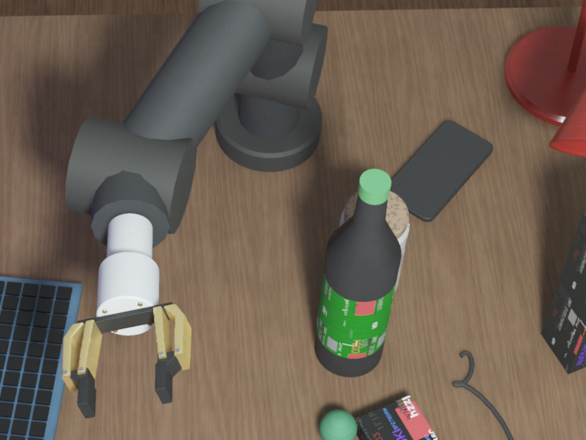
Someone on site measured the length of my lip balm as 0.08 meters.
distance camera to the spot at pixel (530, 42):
1.95 meters
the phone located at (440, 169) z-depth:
1.83 meters
